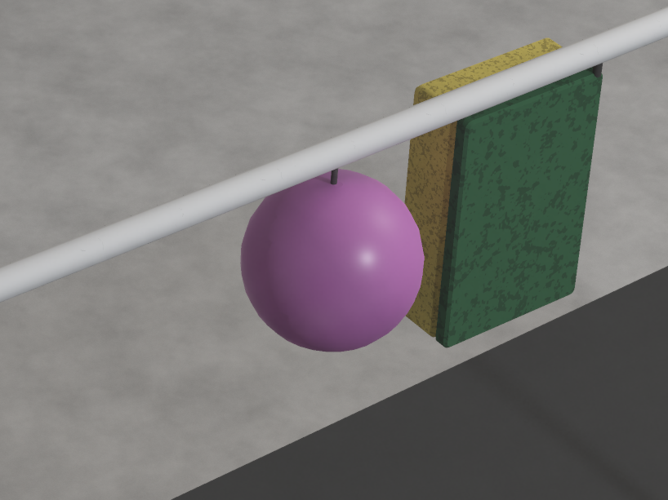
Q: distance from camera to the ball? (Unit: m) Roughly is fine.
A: ~0.84 m
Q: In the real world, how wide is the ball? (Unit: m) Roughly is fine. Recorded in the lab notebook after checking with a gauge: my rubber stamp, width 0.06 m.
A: ~0.06 m
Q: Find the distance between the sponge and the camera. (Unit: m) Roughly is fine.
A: ~0.91 m
